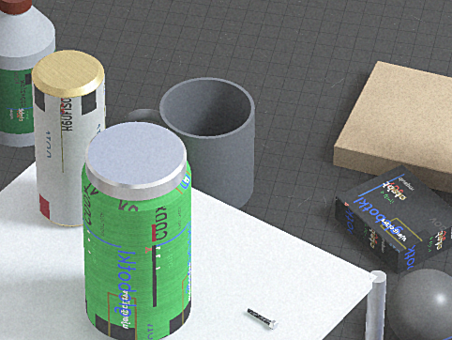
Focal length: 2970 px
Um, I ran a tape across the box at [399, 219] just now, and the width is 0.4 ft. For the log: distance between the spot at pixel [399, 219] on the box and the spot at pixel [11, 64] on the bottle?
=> 1.6 ft.
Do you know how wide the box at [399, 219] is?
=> 0.4 ft.
